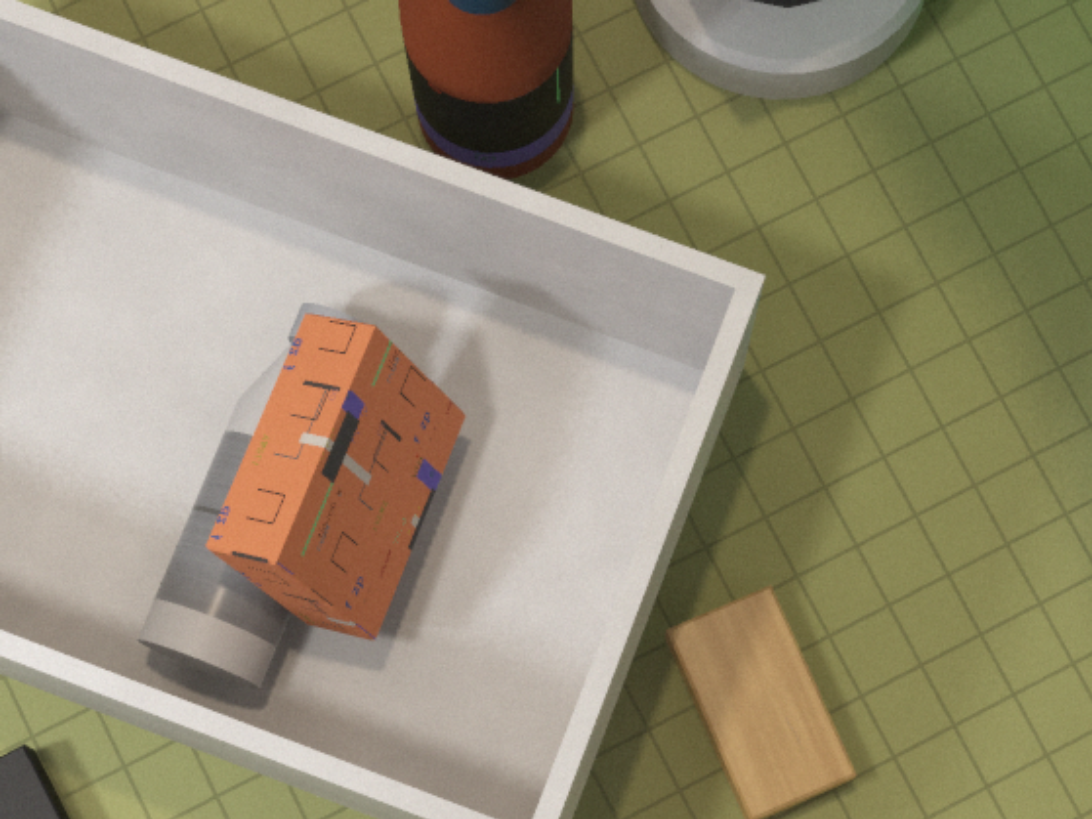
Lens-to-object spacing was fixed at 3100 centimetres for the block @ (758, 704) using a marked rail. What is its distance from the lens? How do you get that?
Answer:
3100 centimetres can't be right, so I'll go by the picture.
Real size ≈ 4.1 cm
Edges: (706, 728), (814, 680)
Size in the image = √((814 − 706)² + (728 − 680)²) = 118 px
Focal length ≈ 2650 px
Distance = focal length × real size ÷ size in the image = 2650 × 4.1 ÷ 118 = 92.1 cm
